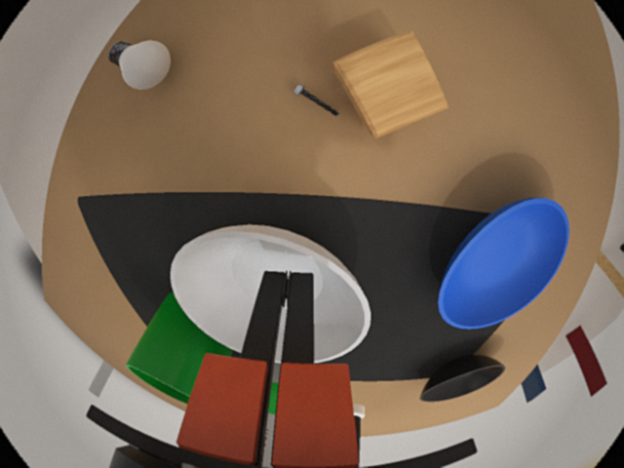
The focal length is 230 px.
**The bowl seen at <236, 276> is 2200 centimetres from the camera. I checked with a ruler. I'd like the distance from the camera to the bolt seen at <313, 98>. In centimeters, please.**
8.8 centimetres.

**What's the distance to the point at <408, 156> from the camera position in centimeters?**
10 centimetres.

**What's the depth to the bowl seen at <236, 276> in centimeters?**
About 15.2 centimetres, going by the photo. Is 2200 centimetres a typo?

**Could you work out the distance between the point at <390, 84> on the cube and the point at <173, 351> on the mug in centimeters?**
20.1 centimetres.

